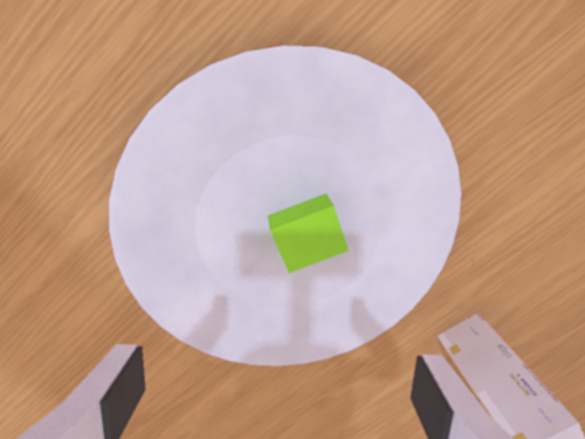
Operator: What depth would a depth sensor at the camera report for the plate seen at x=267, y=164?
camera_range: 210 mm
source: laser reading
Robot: Depth: 210 mm.
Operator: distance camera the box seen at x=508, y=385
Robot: The camera is 239 mm from the box seen at x=508, y=385.
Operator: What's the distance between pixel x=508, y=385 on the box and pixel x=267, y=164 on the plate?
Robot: Straight line: 219 mm.
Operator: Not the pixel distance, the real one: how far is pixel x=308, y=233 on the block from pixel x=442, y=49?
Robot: It comes to 129 mm.
